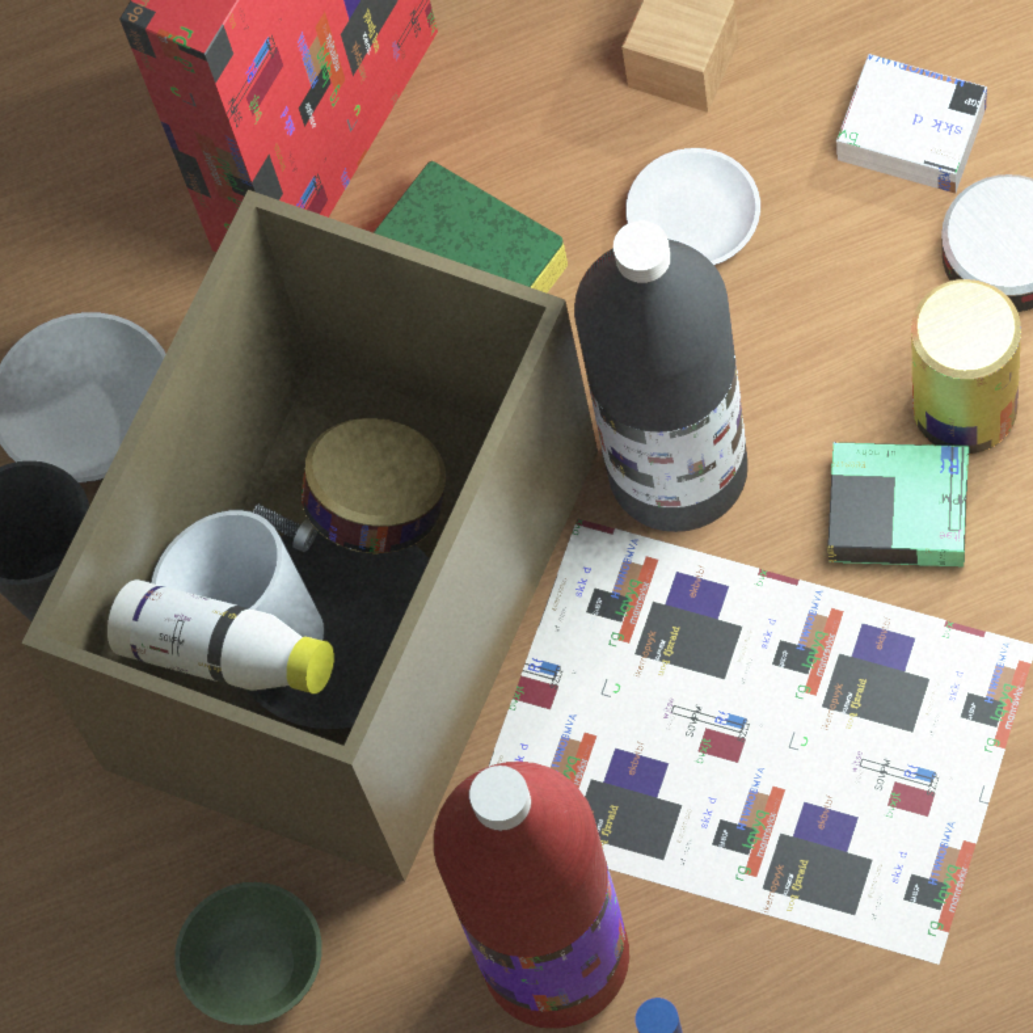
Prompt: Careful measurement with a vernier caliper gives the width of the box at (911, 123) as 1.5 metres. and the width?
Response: 1.5 metres can't be right. It looks like about 0.08 metres.

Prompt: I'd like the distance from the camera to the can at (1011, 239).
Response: Around 2.39 metres

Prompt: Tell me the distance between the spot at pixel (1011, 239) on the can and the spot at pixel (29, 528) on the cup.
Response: Around 0.63 metres

